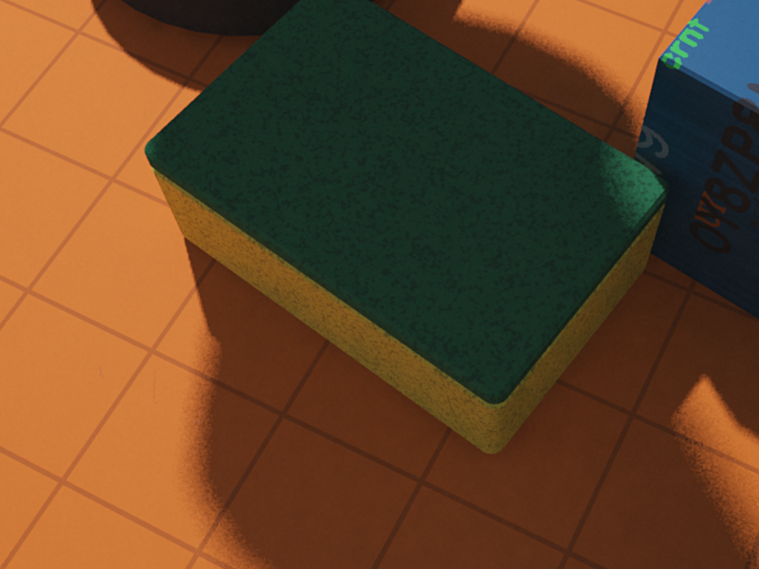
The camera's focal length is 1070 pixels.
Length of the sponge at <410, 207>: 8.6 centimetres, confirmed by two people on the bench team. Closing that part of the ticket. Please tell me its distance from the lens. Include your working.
True span = 8.6 cm (your figure)
Edges: (228, 67), (595, 330)
Apparent span = sqrt((595 - 228)^2 + (330 - 67)^2) = 452 px
Depth = focal length * true span / apparent span = 1070 * 8.6 / 452 = 20.4 cm
